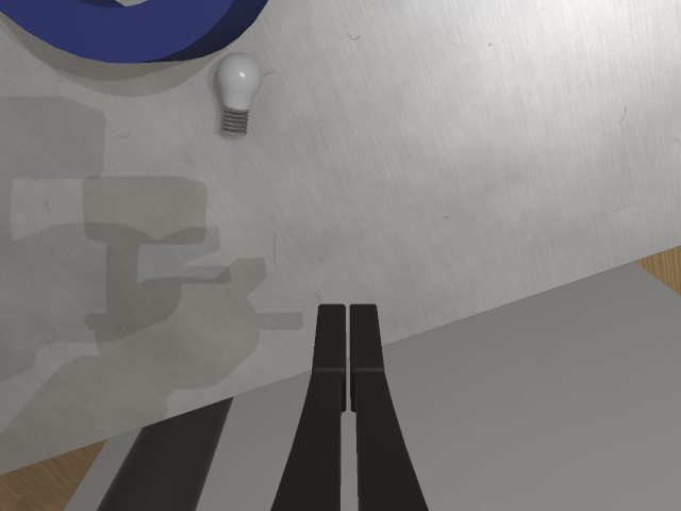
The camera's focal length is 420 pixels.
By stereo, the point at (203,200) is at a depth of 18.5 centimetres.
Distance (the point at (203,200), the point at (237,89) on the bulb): 5.4 centimetres
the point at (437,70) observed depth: 16.1 centimetres
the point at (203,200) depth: 18.5 centimetres
